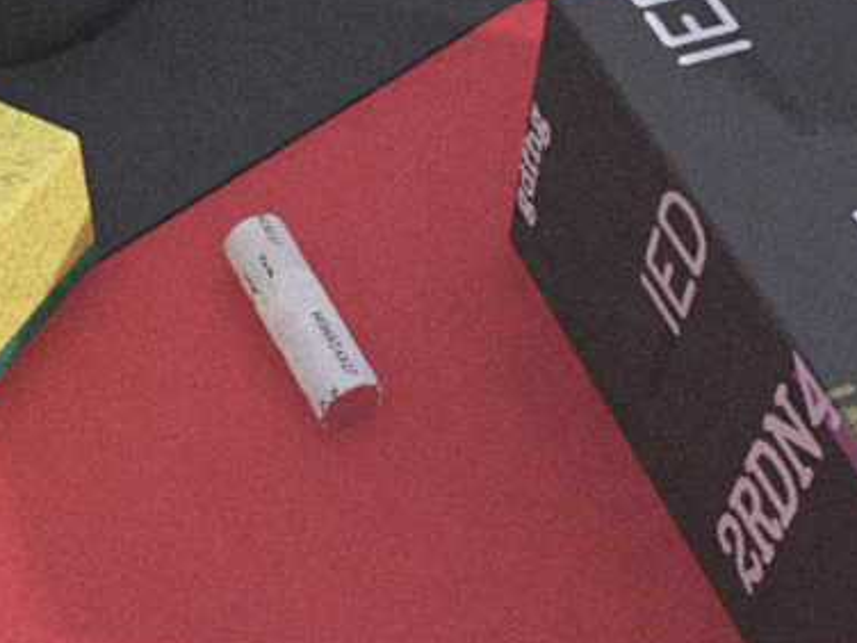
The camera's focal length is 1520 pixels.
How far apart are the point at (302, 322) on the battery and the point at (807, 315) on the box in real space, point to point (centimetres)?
10.8 centimetres
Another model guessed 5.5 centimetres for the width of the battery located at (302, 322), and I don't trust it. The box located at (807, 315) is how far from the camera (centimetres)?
24.2 centimetres
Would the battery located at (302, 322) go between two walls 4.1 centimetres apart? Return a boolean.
True
